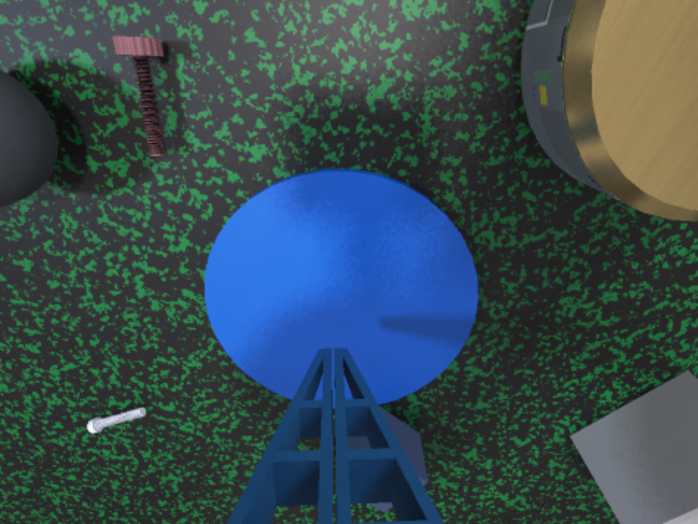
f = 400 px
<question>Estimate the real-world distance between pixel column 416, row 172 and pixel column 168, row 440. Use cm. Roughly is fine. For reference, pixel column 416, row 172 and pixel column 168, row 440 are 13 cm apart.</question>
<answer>13</answer>
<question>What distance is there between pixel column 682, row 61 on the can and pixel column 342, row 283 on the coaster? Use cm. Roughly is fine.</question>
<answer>8</answer>
